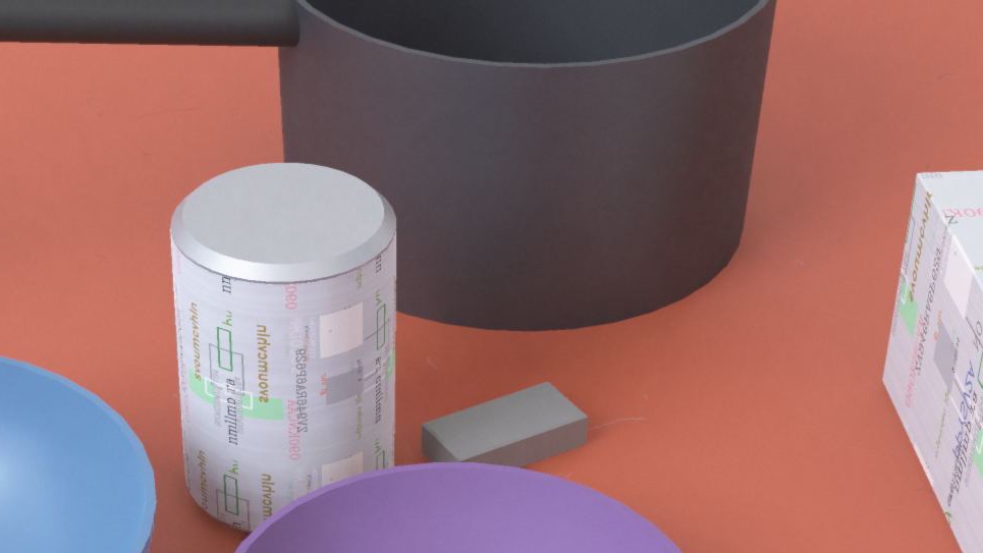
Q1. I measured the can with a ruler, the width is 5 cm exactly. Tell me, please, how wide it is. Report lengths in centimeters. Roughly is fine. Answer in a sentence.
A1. It's 5 cm.

